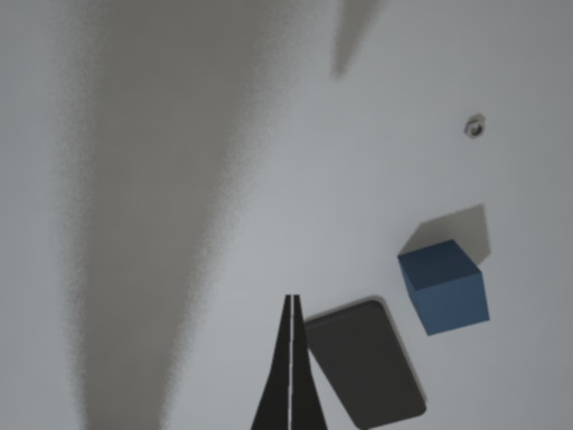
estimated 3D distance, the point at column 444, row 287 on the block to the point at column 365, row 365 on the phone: 11.8 cm
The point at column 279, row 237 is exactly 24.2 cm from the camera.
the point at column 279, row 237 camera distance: 24.2 cm
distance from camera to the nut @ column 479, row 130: 20.4 cm
